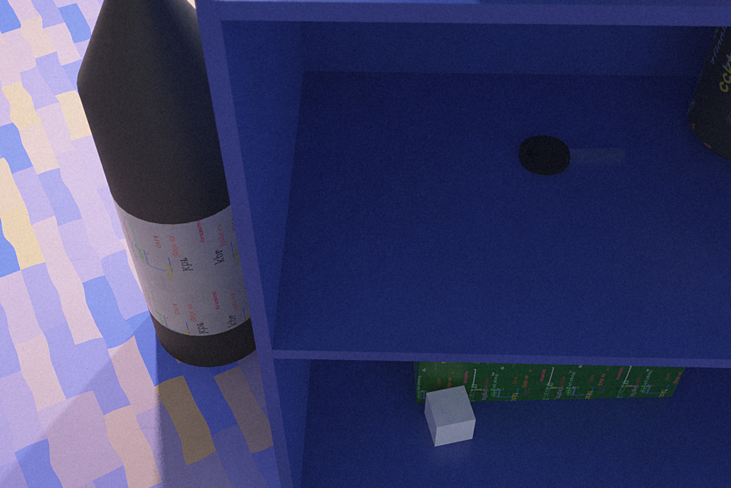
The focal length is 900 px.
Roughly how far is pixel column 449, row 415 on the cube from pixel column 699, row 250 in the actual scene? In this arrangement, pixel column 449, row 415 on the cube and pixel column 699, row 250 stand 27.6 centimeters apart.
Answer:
27.6 centimeters.
